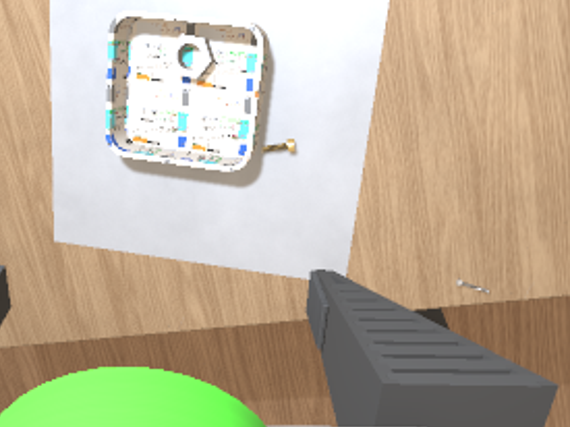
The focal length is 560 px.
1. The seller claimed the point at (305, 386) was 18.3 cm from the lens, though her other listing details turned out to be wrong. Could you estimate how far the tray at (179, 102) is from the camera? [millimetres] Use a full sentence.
In camera coordinates, the tray at (179, 102) has a depth of 477 mm.
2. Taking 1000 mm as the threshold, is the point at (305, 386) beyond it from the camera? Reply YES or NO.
YES
